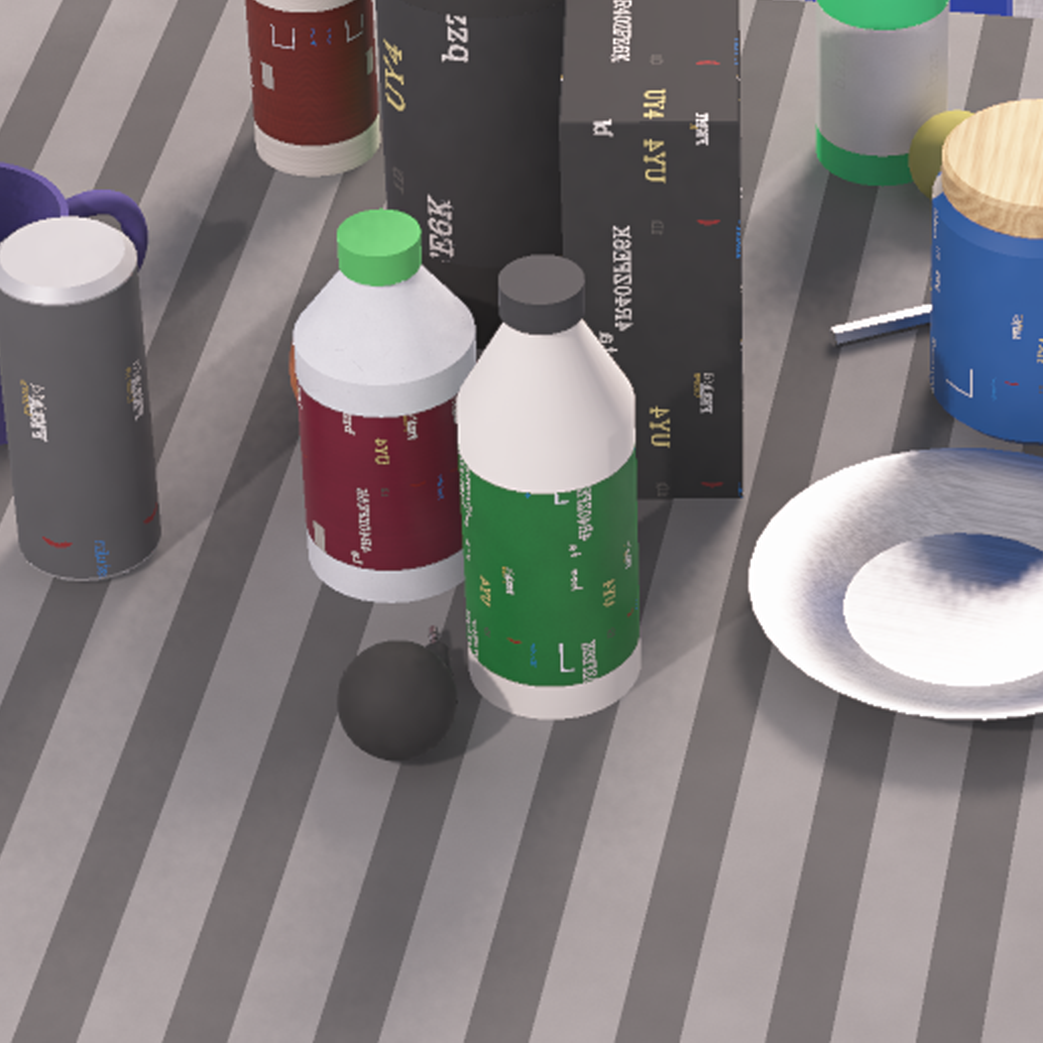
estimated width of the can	5 cm
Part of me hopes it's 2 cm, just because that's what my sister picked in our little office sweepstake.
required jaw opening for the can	5 cm
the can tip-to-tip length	14 cm
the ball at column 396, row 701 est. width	4 cm
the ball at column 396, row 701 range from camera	186 cm
